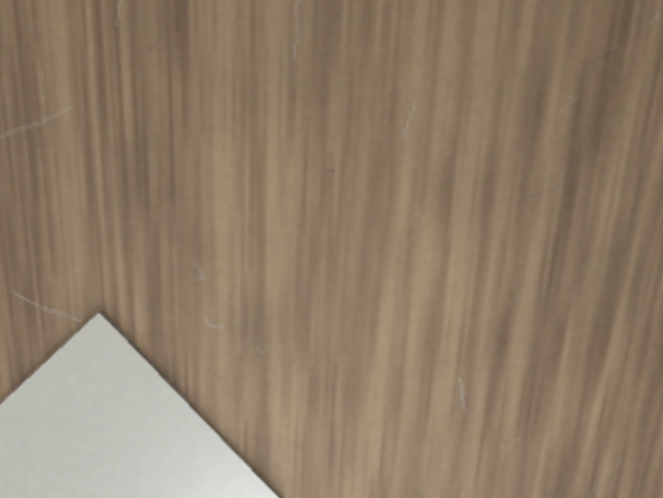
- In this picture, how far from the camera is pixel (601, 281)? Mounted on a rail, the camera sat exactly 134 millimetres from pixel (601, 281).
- 134 millimetres
